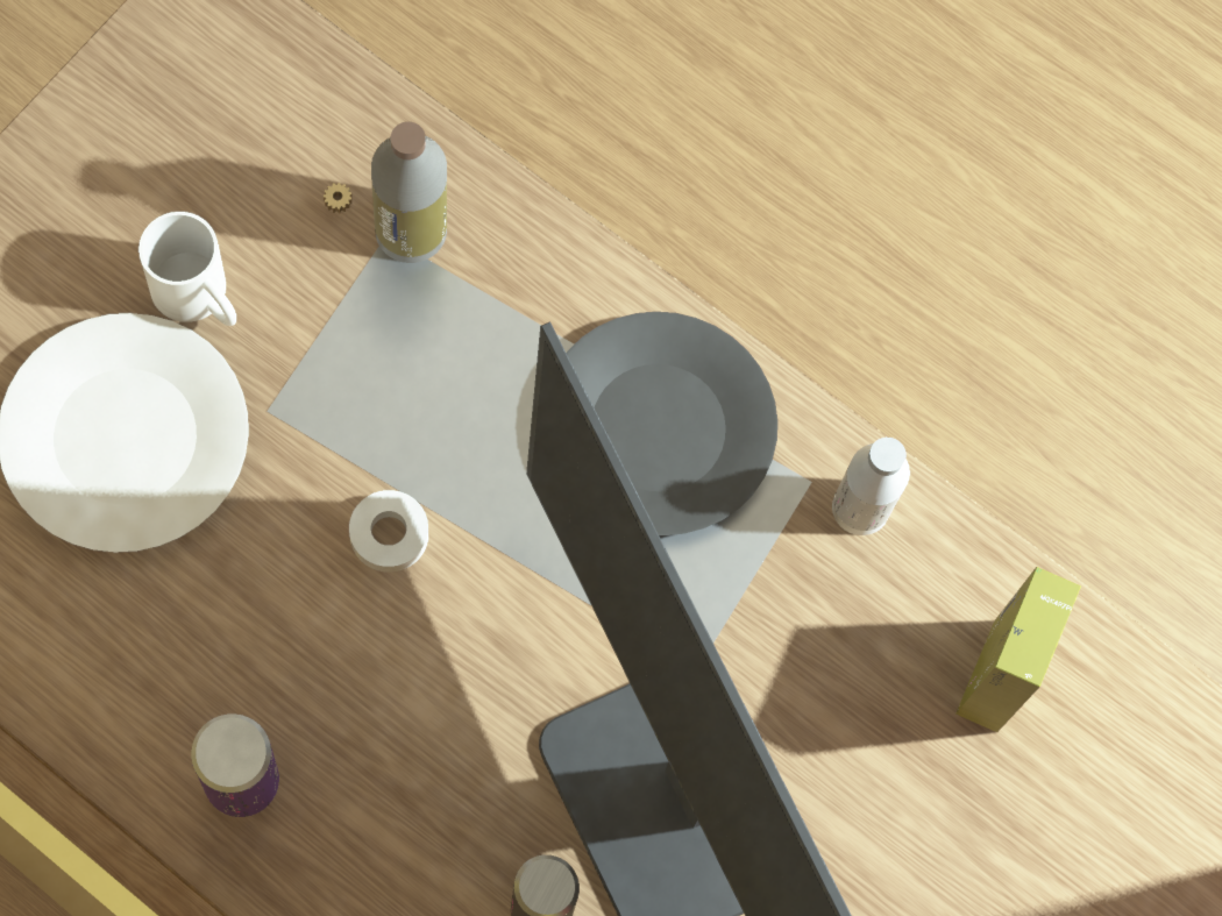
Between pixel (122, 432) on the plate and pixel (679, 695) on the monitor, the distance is 0.64 m.
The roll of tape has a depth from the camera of 2.4 m.
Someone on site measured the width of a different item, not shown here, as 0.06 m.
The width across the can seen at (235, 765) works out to 0.06 m.
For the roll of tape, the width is 0.07 m.
